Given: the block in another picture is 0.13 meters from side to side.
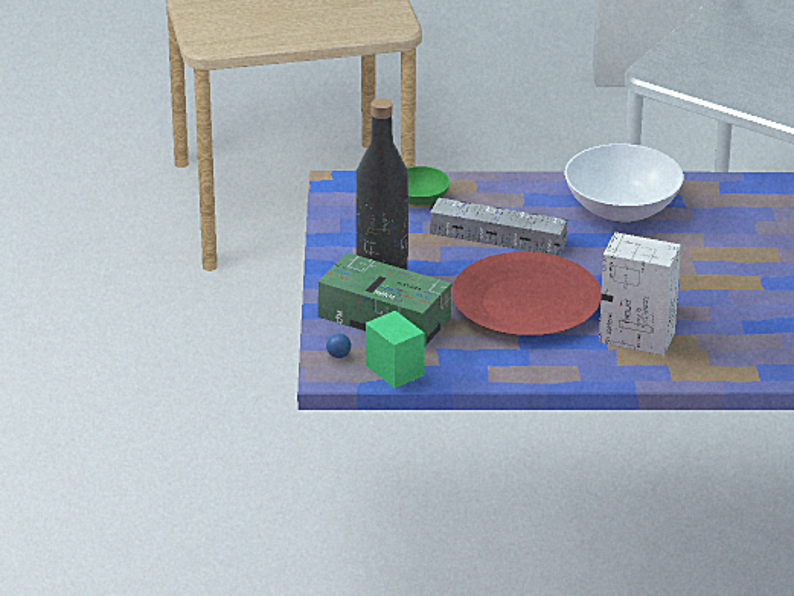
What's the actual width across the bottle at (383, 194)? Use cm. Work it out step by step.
Distance ≈ 396.7 cm
Edges: (355, 183), (407, 183)
Apparent size = 407 - 355 = 52 px
Focal length ≈ 2760 px
Actual size = distance × apparent size / focal length = 396.7 × 52 / 2760 = 7.5 cm
